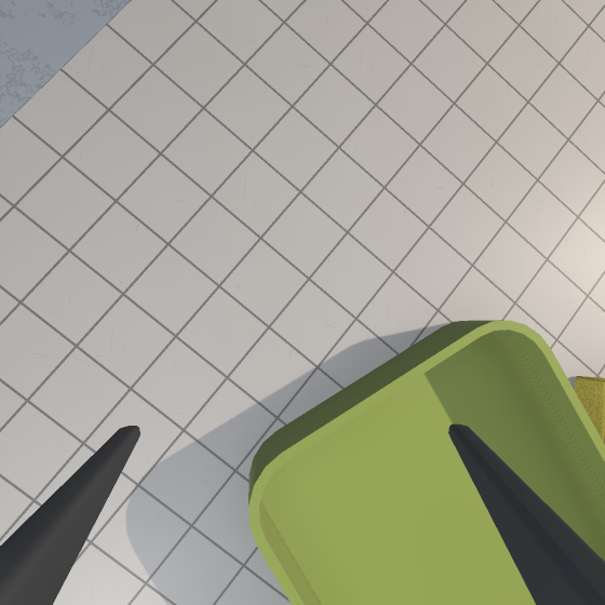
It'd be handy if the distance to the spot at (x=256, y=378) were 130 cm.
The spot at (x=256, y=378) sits 32 cm from the camera.
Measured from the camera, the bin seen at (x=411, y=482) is 33 cm away.
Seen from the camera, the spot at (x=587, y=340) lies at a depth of 36 cm.
